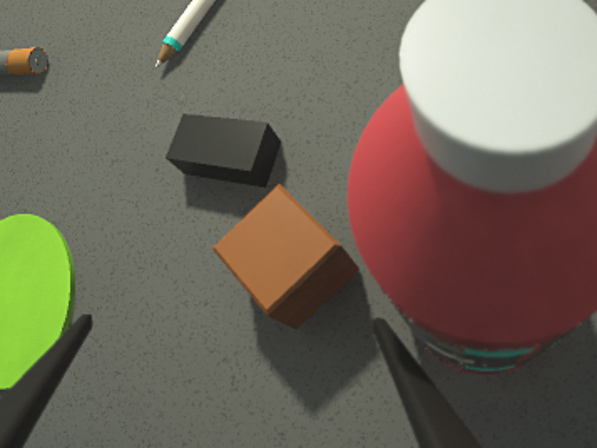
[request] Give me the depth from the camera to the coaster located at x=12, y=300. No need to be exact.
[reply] 26 cm
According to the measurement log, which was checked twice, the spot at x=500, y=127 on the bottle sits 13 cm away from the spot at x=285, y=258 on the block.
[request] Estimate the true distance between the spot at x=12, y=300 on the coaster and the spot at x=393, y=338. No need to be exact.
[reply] 22 cm
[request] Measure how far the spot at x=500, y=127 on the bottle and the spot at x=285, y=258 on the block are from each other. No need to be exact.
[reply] 13 cm
